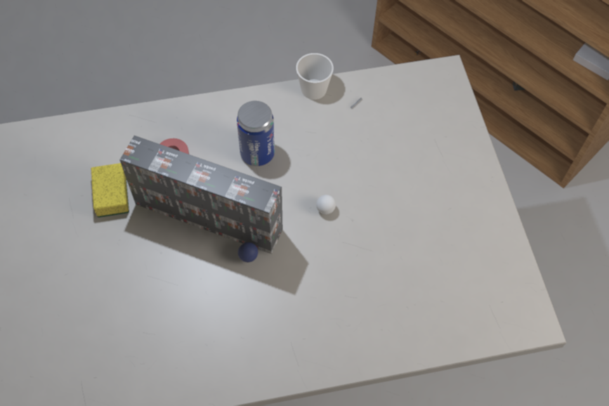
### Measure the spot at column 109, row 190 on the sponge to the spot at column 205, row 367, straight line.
about 0.41 metres

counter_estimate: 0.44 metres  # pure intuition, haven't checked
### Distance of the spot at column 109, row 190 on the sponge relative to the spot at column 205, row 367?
about 0.41 metres

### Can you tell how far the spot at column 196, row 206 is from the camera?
about 1.53 metres

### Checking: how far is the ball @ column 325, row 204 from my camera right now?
about 1.6 metres

